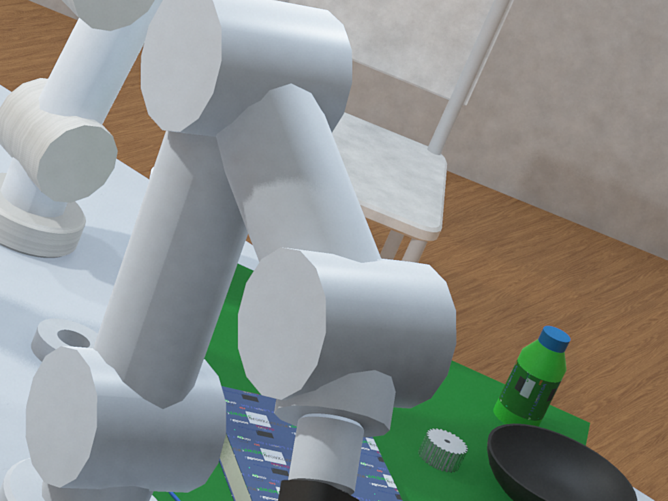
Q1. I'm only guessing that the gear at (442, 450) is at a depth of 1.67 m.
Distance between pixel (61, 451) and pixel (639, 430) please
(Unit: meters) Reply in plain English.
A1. Close to 3.27 m.

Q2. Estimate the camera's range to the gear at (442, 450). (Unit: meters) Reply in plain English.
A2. 2.31 m or so.

